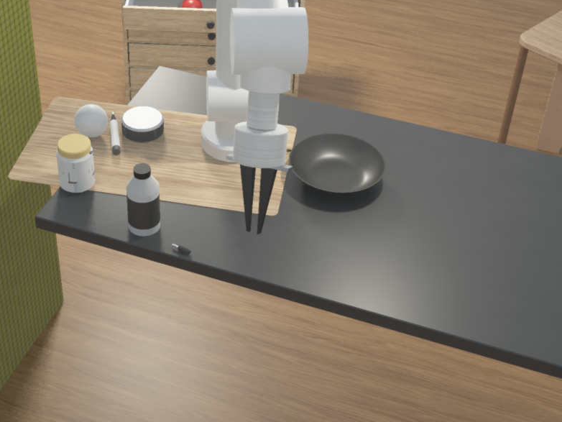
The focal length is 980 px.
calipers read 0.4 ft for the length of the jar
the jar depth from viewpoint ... 6.5 ft.
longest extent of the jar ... 0.4 ft.
